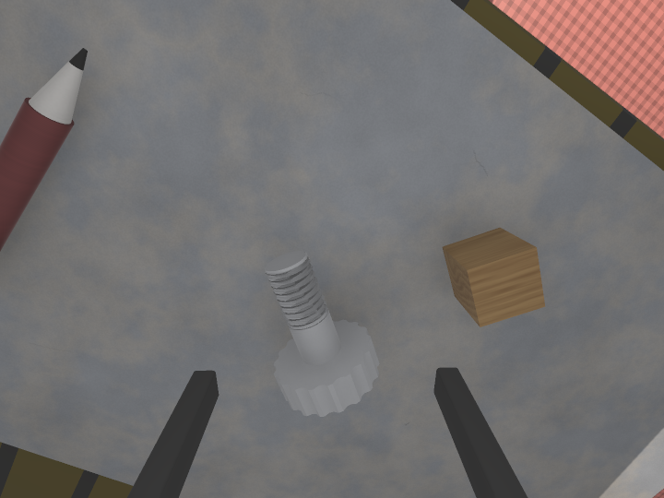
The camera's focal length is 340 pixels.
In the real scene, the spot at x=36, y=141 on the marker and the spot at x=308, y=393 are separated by 146mm, point to point.
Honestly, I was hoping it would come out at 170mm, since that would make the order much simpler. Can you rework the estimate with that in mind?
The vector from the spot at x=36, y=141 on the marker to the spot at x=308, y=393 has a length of 146mm.
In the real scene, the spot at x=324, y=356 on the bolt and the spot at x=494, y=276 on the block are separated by 81mm, point to point.
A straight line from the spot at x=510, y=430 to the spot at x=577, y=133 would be 178mm long.
